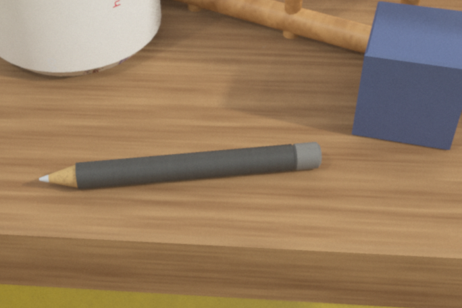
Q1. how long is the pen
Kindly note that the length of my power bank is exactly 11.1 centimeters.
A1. Roughly 9.2 centimeters.

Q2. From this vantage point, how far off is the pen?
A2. Roughly 23.3 centimeters.

